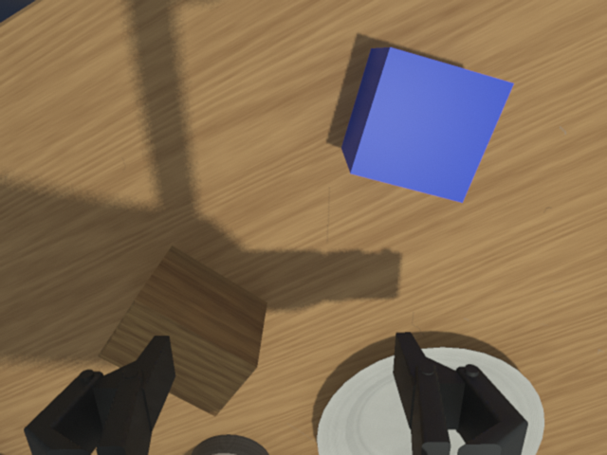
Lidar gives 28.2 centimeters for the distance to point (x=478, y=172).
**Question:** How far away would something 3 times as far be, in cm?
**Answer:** 84.6 centimeters

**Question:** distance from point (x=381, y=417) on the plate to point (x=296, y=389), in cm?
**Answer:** 7.7 centimeters

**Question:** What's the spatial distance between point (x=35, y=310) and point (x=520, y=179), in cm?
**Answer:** 36.7 centimeters

